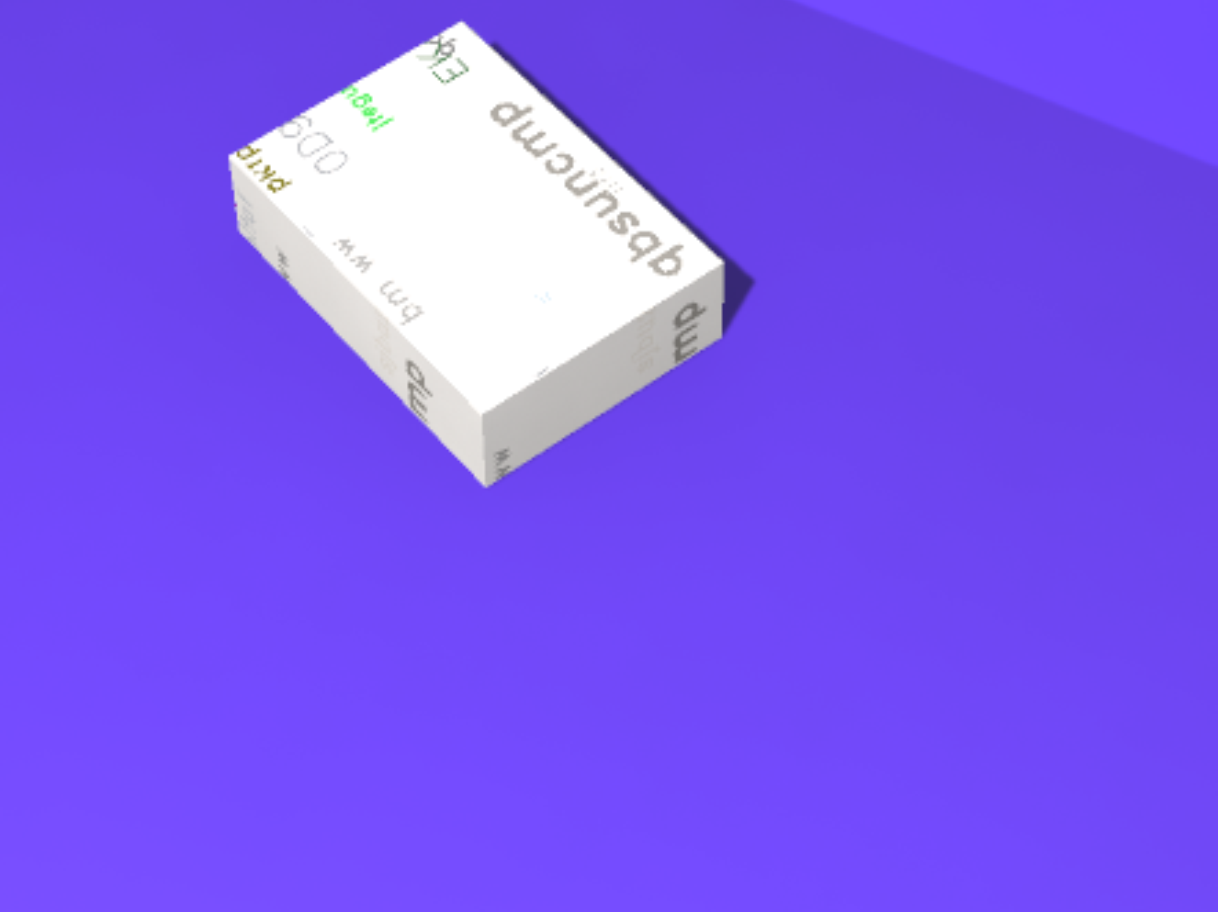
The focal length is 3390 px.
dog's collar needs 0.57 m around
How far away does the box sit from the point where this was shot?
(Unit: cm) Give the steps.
Actual span ≈ 9.7 cm
Edge pixels: (333, 94), (624, 395)
Span in pixels = √((624 − 333)² + (395 − 94)²) = 419 px
Distance = focal length × actual span ÷ span in pixels = 3390 × 9.7 ÷ 419 = 78.5 cm
